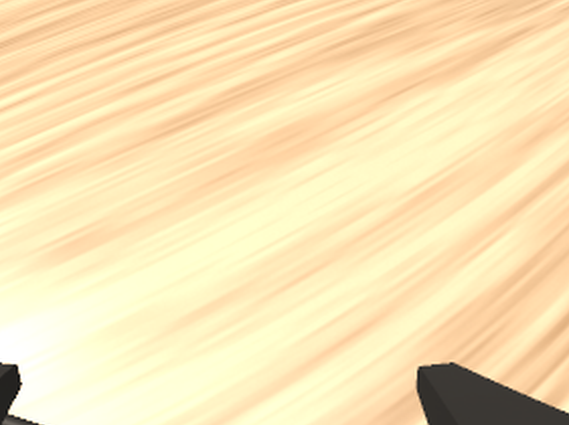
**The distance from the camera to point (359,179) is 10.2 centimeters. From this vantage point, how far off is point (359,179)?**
10.2 centimeters.

